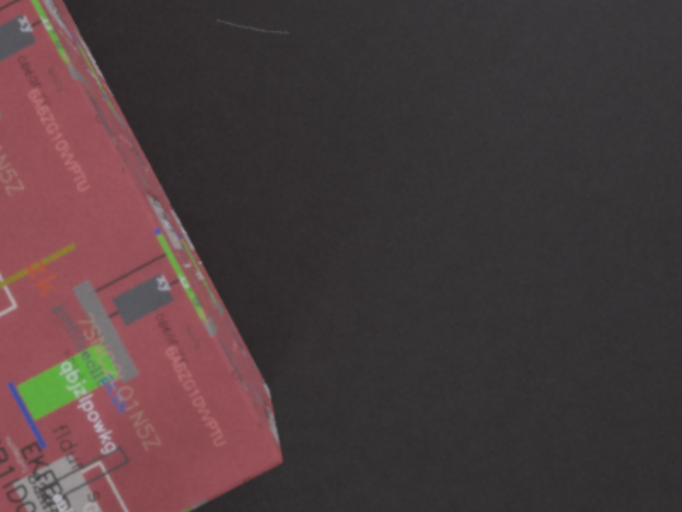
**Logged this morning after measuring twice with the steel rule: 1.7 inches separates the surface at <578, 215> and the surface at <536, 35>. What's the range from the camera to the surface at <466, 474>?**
7.9 inches.

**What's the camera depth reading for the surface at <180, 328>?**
4.9 inches.

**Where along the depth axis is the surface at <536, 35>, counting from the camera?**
The depth is 8 inches.

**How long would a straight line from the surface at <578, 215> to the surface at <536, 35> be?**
It comes to 1.7 inches.

